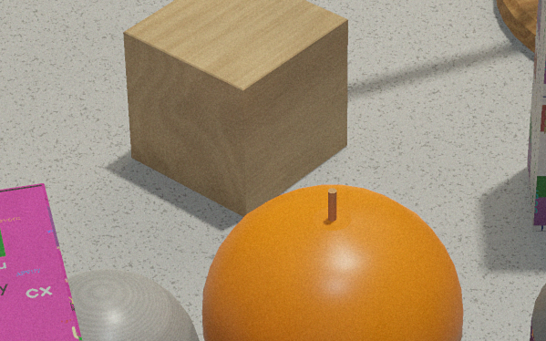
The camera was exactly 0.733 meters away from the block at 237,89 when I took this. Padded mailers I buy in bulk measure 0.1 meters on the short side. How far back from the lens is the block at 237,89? 0.733 meters
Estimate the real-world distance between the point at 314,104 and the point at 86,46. 0.12 meters
